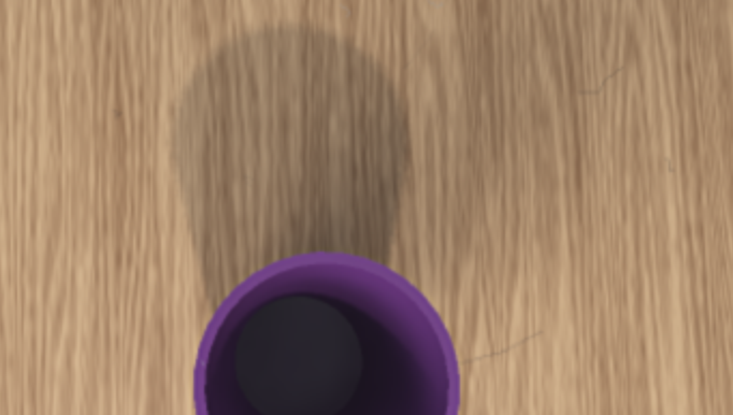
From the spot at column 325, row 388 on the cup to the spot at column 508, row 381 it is 63 millimeters.
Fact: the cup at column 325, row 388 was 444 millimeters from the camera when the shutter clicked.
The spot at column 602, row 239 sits 461 millimeters from the camera.
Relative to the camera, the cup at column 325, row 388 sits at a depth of 444 millimeters.
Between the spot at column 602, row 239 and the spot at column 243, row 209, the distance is 117 millimeters.
